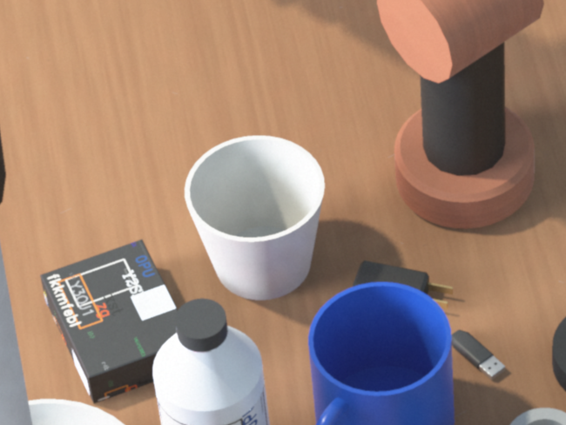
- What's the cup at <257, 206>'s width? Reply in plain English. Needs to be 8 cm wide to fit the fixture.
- The span of the cup at <257, 206> from edge to edge is 9 cm.
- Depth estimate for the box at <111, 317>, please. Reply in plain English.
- The camera is separated from the box at <111, 317> by 181 cm.
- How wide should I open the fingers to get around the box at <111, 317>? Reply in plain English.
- In reality, the box at <111, 317> is 7 cm wide.
